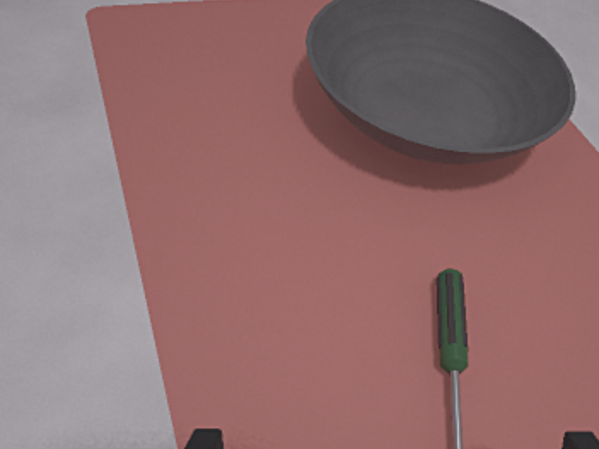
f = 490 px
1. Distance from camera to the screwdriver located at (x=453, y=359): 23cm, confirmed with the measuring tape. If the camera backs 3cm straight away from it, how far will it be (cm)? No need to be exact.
26cm.
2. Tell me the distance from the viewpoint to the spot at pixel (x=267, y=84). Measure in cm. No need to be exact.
39cm.
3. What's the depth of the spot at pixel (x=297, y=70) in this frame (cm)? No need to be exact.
40cm.
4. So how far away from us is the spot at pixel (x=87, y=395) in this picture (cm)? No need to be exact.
23cm.
